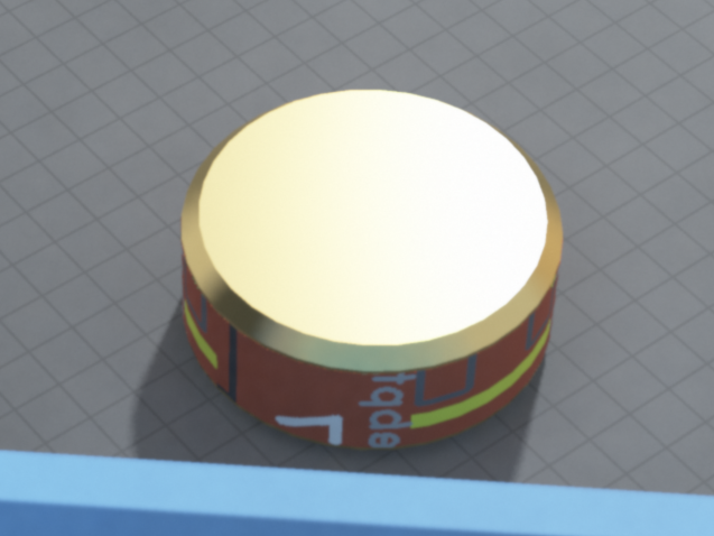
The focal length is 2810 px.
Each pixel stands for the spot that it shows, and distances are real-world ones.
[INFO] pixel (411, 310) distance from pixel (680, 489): 73 millimetres.
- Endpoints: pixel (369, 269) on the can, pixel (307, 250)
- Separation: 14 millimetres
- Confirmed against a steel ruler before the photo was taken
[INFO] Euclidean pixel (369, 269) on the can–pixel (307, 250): 14 millimetres.
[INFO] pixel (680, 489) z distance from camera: 601 millimetres.
